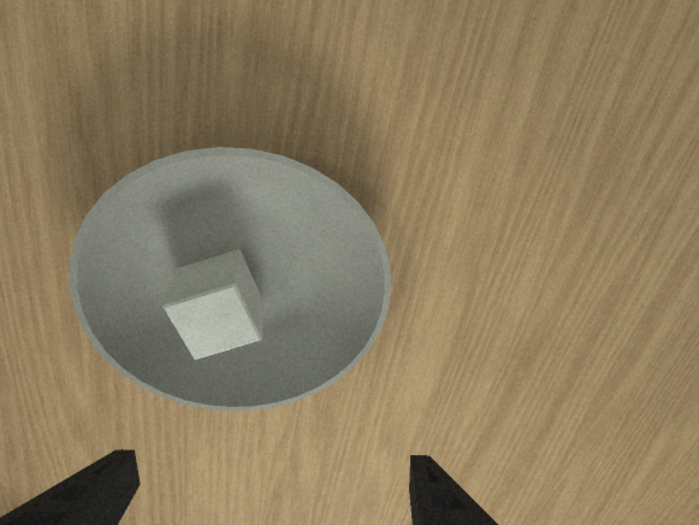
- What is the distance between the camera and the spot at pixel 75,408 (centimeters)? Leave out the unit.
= 25.9
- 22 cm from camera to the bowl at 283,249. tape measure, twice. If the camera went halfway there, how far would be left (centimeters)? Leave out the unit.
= 11
